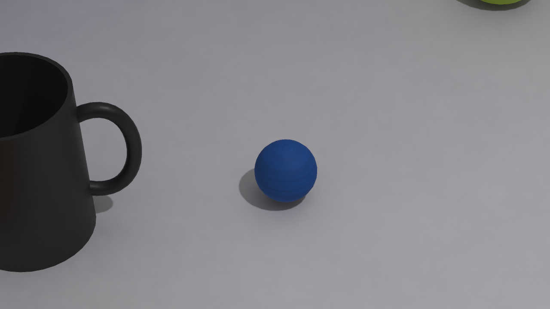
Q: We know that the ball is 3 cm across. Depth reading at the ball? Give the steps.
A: Physical size ≈ 3.0 cm, as given
Edge pixels: (254, 171), (316, 171)
Size in the image = 316 - 254 = 62 px
Focal length ≈ 1050 px
Depth = focal length · physical size / size in the image = 1050 · 3.0 / 62 = 50.8 cm
